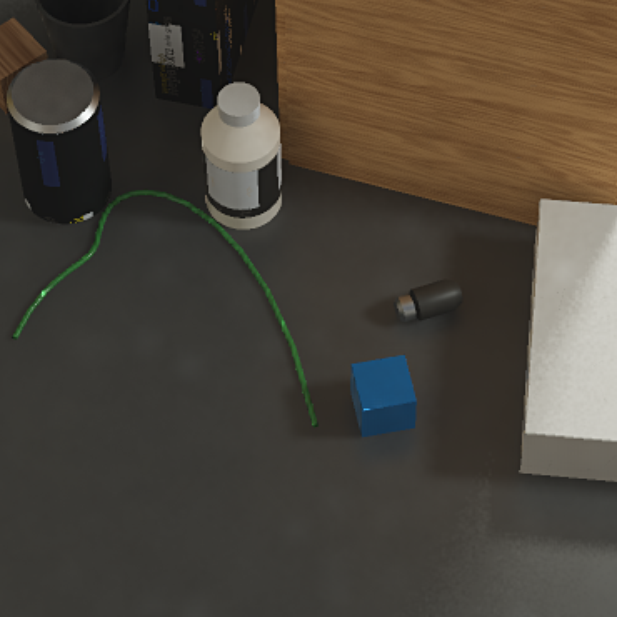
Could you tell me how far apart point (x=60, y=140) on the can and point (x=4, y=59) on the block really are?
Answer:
0.5 feet
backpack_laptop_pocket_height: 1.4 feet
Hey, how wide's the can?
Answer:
0.2 feet
